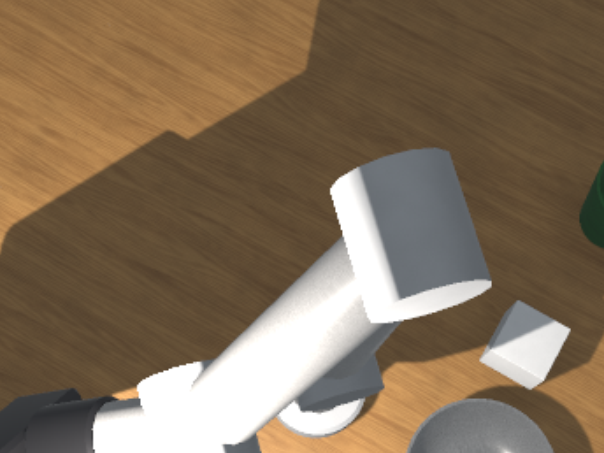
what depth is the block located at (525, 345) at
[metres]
1.082

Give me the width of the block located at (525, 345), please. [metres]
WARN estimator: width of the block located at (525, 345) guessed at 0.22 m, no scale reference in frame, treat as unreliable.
0.058

